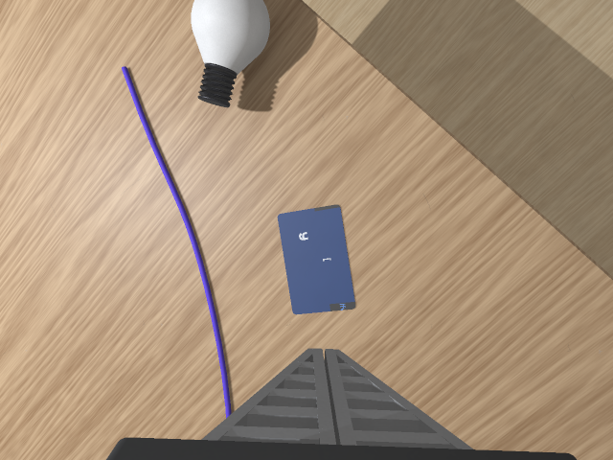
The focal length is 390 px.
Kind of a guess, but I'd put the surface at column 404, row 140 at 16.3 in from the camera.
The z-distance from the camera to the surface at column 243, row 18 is 10.8 in.
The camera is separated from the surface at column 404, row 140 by 11.9 in.
